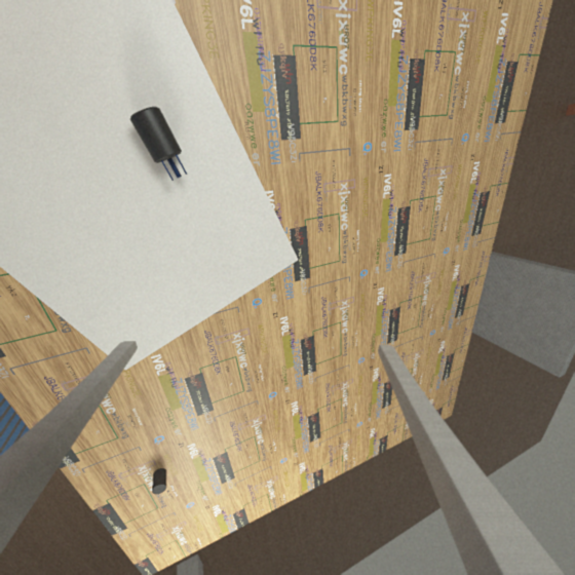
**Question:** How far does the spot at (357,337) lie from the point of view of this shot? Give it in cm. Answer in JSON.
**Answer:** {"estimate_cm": 41}

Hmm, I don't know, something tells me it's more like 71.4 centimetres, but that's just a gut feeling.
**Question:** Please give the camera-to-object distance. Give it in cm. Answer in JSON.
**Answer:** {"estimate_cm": 41}

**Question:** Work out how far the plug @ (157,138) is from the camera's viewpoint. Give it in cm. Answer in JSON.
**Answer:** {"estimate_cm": 20.4}

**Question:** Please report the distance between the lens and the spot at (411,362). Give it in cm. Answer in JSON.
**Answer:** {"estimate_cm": 49}

